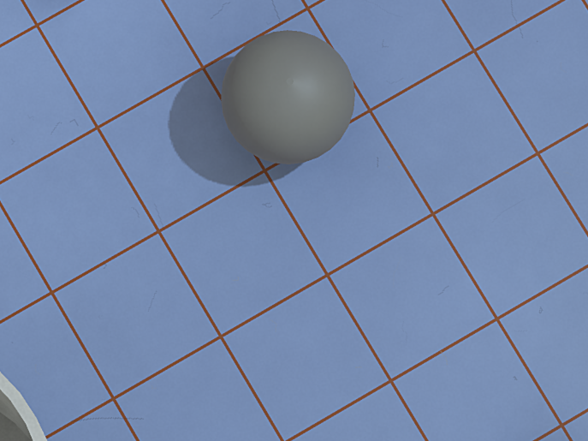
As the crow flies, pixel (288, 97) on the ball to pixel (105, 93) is 64 mm.
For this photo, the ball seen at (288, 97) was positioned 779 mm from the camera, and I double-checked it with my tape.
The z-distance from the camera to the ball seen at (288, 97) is 779 mm.
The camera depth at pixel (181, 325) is 804 mm.
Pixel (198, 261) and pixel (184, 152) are 32 mm apart.
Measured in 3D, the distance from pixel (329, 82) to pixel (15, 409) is 136 mm.
